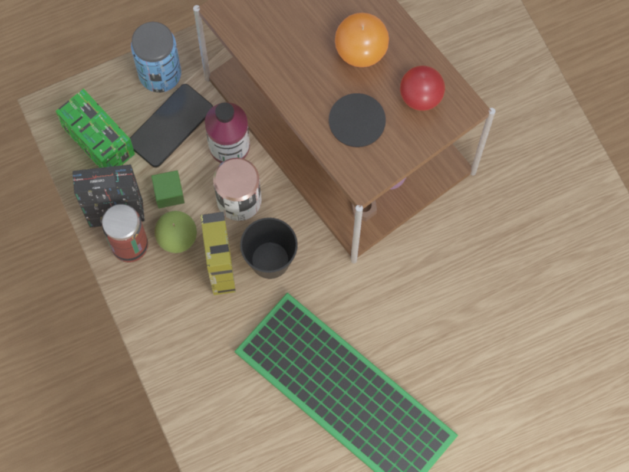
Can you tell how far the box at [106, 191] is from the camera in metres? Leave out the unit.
2.33
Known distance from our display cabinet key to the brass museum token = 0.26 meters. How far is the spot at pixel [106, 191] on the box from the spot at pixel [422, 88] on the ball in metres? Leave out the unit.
0.52
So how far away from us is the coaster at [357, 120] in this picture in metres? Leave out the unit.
2.25
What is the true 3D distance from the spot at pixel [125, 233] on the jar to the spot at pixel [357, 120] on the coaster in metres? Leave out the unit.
0.41
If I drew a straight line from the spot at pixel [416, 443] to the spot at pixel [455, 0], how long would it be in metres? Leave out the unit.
0.78
